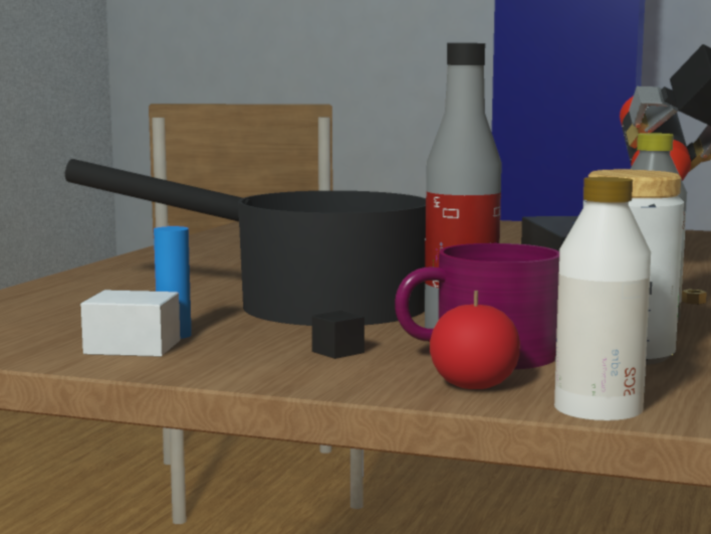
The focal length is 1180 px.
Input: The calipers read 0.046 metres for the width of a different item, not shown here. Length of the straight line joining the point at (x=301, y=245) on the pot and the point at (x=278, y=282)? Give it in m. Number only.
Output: 0.039
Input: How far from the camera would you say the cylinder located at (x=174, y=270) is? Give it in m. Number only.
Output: 0.931
